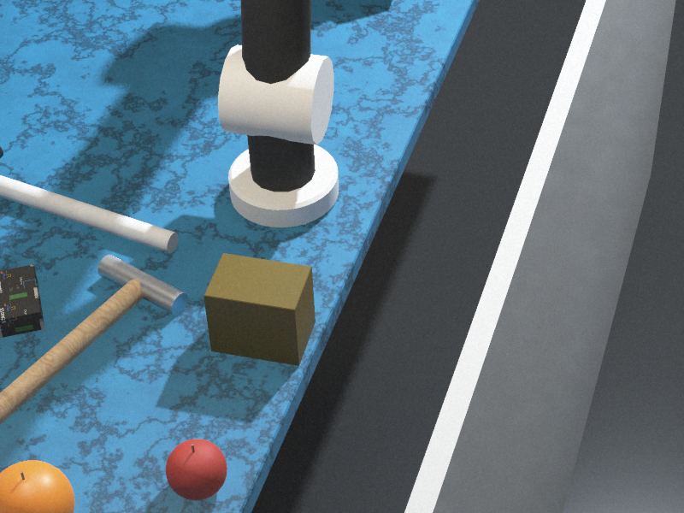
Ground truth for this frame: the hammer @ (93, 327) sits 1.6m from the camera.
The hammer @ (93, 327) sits 1.6m from the camera.
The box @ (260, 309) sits 1.53m from the camera.
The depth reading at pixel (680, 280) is 2.78m.
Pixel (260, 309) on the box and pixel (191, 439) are 0.16m apart.
